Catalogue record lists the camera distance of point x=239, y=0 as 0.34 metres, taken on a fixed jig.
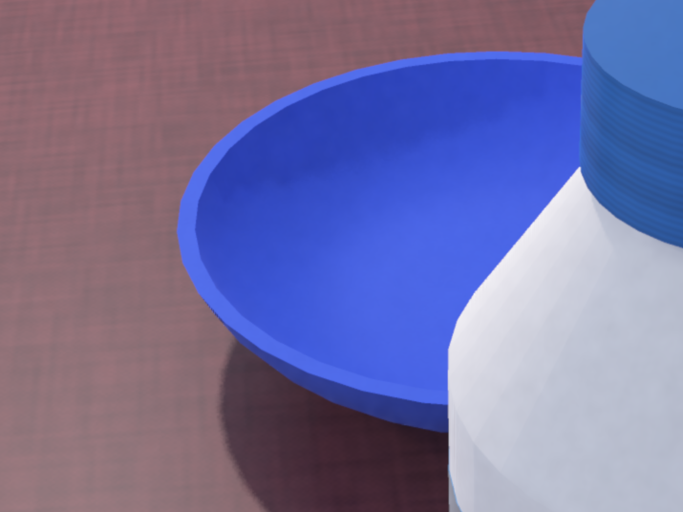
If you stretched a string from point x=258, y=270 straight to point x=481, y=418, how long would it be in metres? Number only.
0.121

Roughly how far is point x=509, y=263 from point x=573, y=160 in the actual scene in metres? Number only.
0.136

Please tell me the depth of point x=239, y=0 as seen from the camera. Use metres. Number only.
0.34

